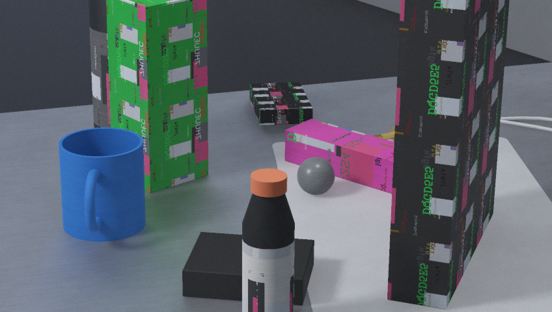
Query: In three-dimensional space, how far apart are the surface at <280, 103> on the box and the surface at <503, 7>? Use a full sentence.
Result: The direct distance between the surface at <280, 103> on the box and the surface at <503, 7> works out to 0.425 metres.
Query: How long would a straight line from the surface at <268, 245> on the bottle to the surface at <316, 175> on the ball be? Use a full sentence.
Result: Measured in 3D, the distance from the surface at <268, 245> on the bottle to the surface at <316, 175> on the ball is 0.3 metres.
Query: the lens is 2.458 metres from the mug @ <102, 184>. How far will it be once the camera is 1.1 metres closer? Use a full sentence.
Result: It works out to 1.358 metres.
